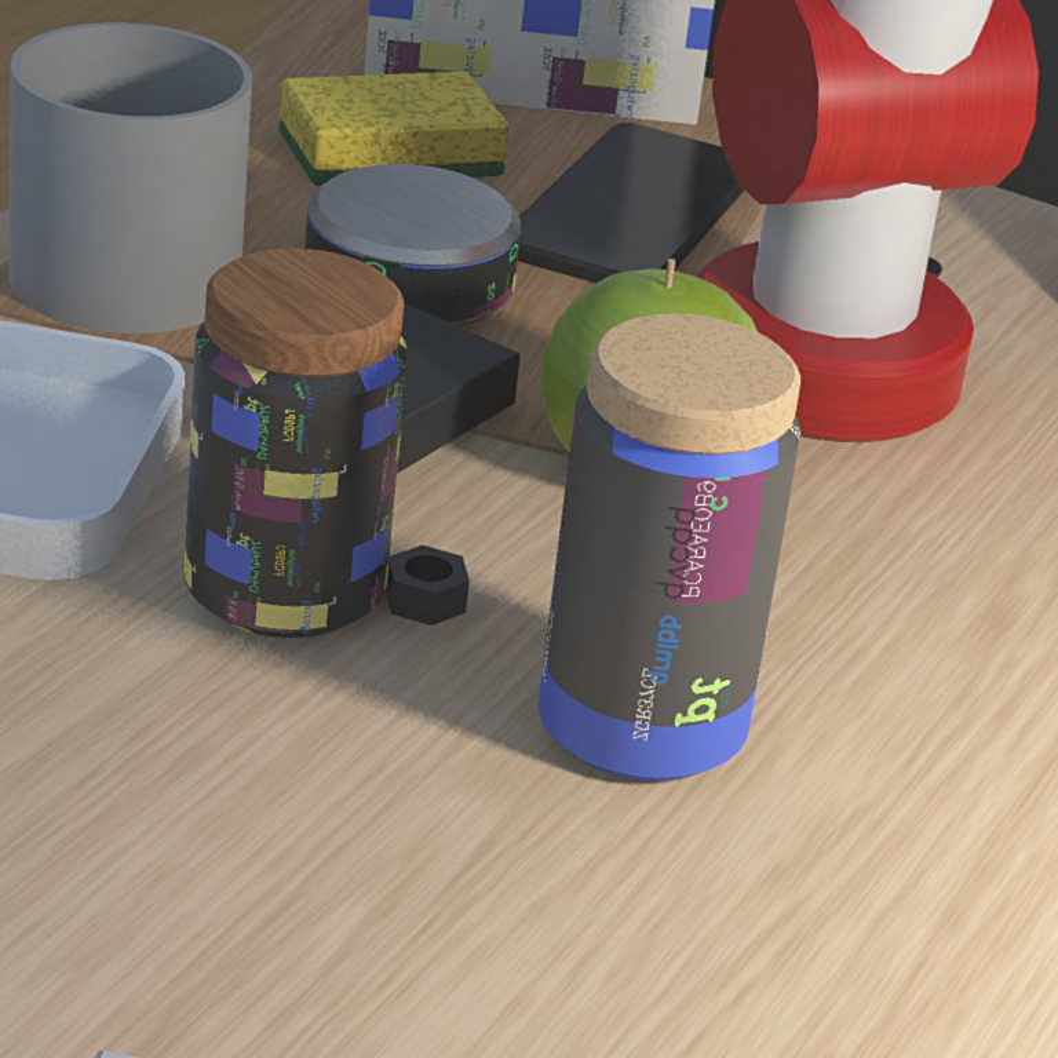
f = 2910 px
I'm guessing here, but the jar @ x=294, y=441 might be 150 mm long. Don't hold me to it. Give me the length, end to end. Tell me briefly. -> Around 126 mm long.
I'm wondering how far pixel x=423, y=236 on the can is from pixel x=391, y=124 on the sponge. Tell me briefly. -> 124 mm
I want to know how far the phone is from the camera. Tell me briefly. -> Roughly 1249 mm from the viewpoint.
